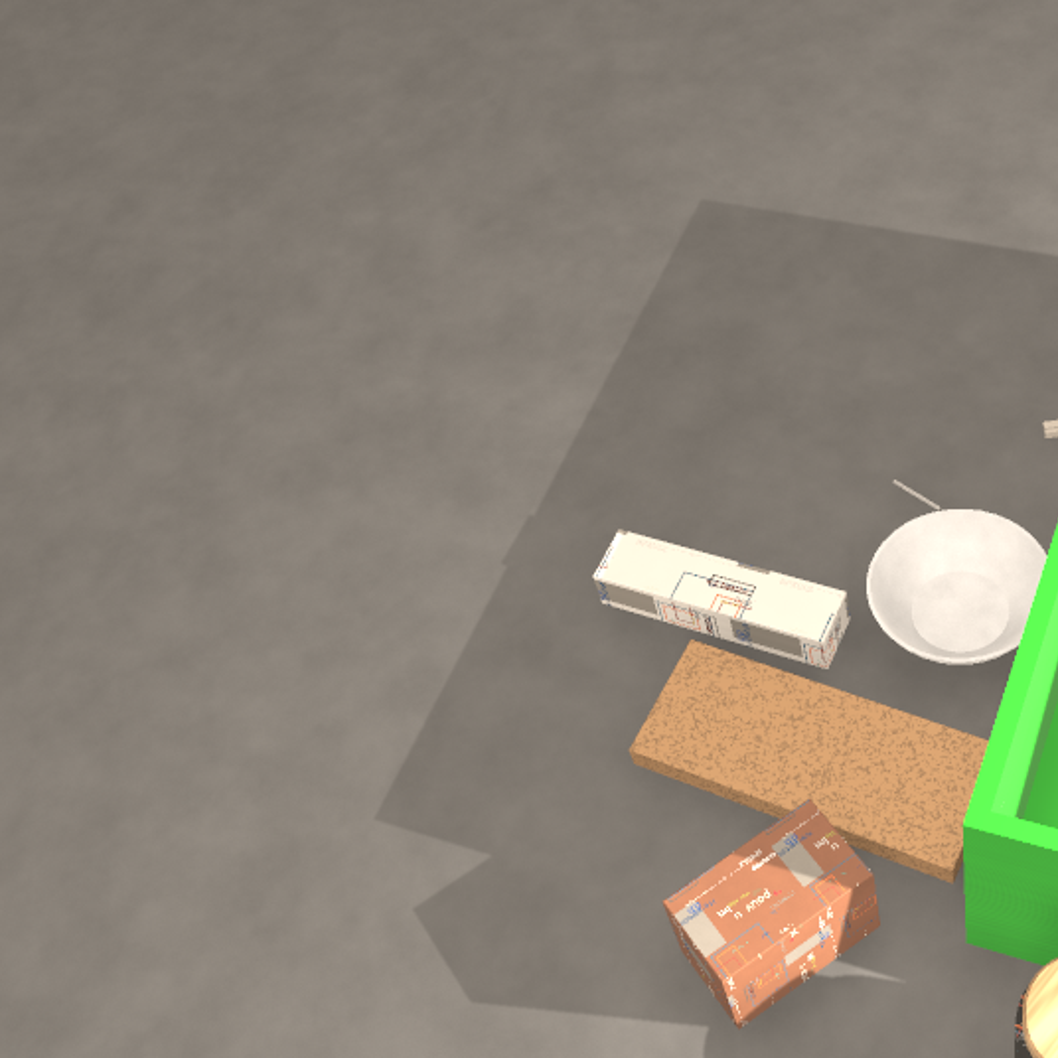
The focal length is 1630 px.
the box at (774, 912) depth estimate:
100 centimetres
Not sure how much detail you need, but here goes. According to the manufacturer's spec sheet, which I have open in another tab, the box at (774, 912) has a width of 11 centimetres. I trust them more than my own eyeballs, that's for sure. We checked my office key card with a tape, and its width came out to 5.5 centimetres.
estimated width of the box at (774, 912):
11 centimetres
